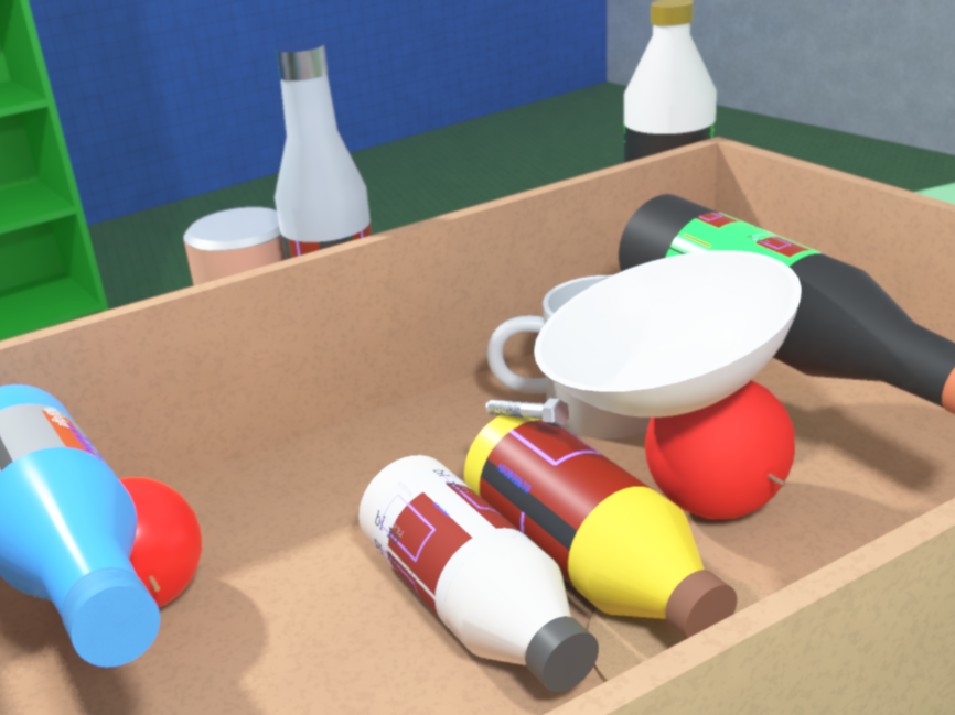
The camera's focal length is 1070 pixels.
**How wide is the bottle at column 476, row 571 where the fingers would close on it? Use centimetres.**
About 5.4 cm.

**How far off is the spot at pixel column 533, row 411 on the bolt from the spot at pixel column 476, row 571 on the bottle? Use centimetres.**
About 10.3 cm.

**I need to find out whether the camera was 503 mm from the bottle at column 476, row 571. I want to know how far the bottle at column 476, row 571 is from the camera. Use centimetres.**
About 47.9 cm.

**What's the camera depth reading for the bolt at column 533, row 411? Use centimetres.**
About 54.7 cm.

